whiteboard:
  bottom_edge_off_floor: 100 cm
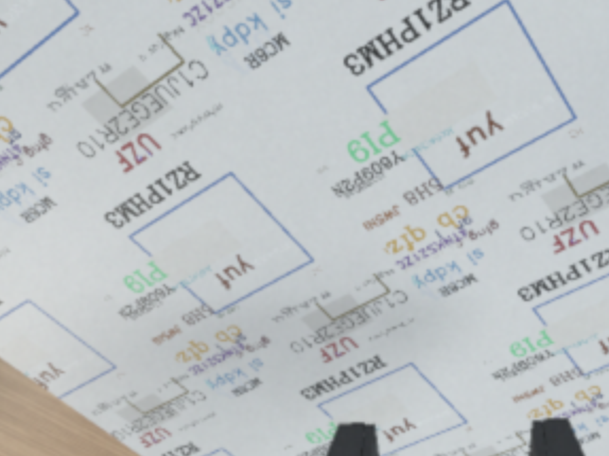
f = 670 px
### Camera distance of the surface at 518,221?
13 cm

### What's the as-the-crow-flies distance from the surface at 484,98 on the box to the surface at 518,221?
3 cm

